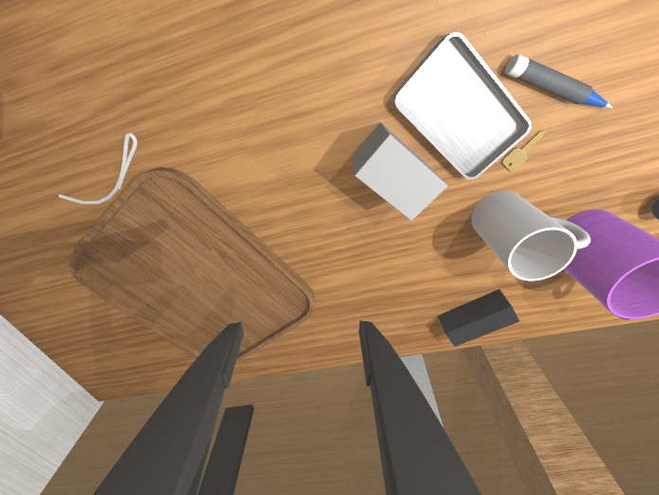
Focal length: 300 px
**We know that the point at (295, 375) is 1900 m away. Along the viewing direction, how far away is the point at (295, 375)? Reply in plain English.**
Roughly 1942 millimeters. The 1900 m figure must have the wrong number or unit.

